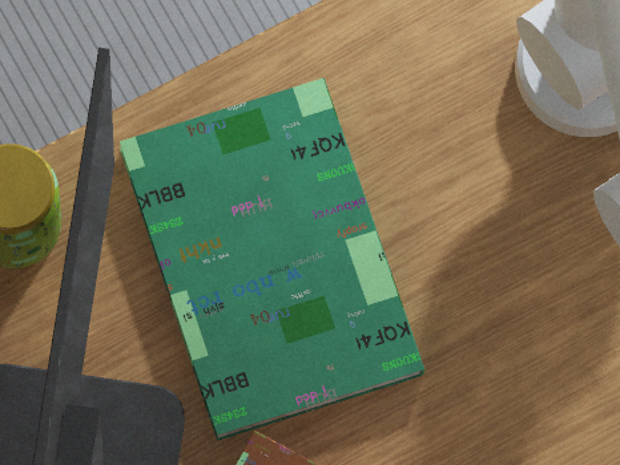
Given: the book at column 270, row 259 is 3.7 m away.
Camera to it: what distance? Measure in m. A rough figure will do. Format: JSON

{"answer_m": 3.7}

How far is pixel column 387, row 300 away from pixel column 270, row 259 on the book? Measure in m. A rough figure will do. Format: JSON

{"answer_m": 0.1}

